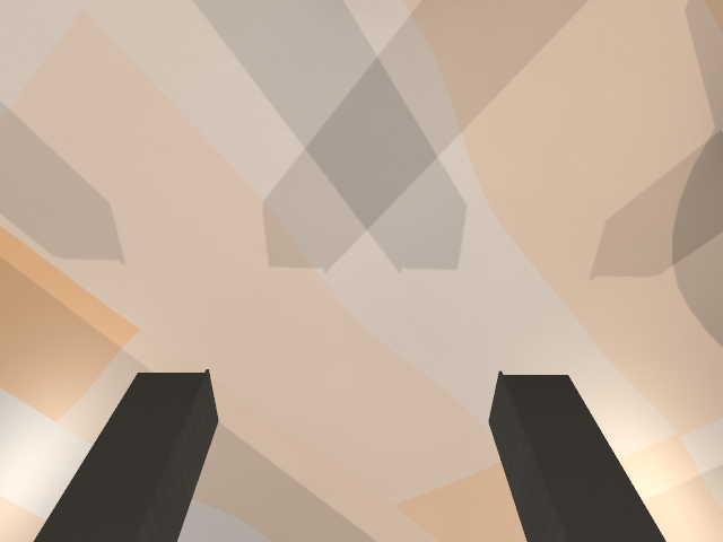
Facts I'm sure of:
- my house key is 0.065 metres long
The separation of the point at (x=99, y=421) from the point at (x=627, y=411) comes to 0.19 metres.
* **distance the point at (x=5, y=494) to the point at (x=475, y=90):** 0.233 metres
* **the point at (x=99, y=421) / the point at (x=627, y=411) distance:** 0.19 metres
